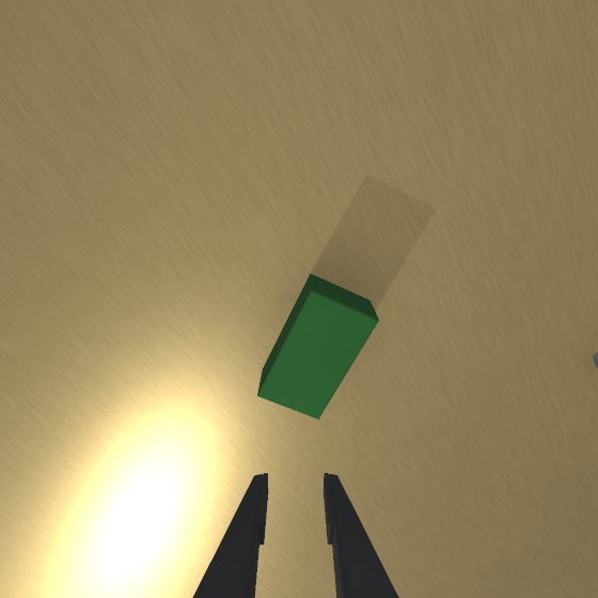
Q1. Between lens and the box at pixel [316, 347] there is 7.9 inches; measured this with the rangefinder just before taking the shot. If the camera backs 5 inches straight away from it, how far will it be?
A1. 12.9 inches

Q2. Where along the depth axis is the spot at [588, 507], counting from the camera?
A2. ~11.4 inches

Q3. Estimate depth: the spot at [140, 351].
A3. ~9.4 inches

